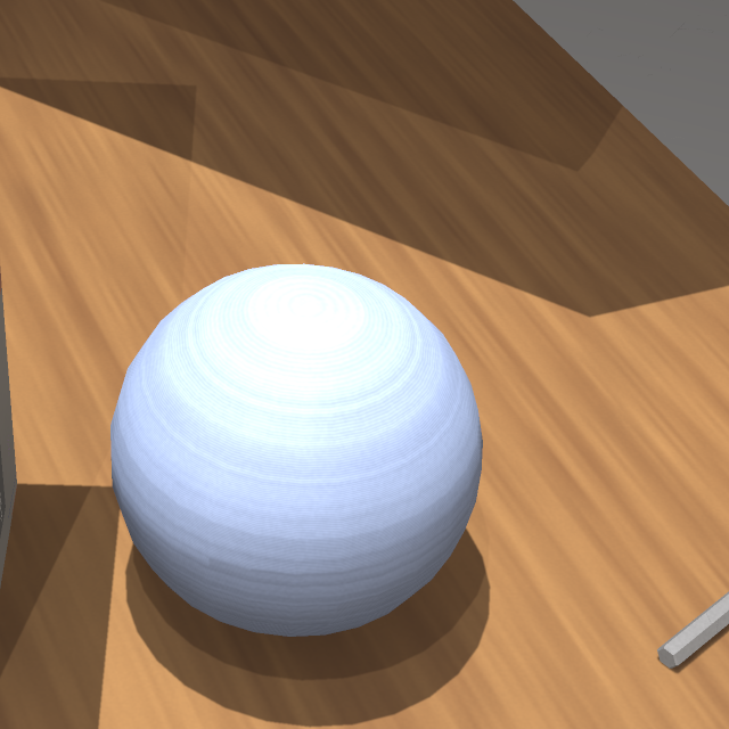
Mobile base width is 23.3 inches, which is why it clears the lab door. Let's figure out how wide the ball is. I'd say 2.5 inches.
